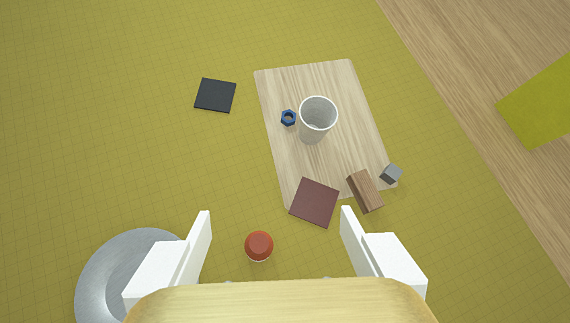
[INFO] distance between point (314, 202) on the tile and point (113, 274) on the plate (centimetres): 38.4
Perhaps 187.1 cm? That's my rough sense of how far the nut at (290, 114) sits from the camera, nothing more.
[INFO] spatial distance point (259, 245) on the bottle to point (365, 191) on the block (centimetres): 24.8
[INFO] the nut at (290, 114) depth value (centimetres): 64
